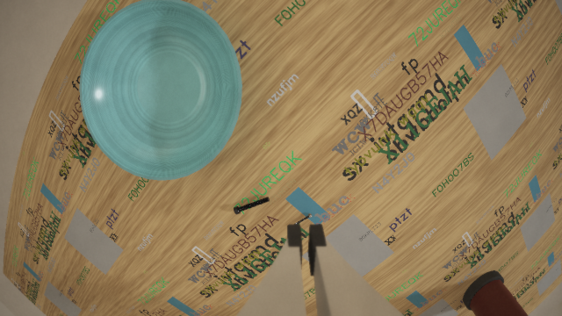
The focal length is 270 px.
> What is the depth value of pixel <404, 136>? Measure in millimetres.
Approximately 286 mm.
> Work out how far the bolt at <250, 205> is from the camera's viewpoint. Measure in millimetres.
Around 306 mm.
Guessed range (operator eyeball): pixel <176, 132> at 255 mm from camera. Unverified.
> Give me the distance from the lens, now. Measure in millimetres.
Somewhere near 279 mm.
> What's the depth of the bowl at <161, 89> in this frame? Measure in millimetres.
That's 266 mm.
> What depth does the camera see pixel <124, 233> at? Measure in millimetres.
It's about 333 mm away.
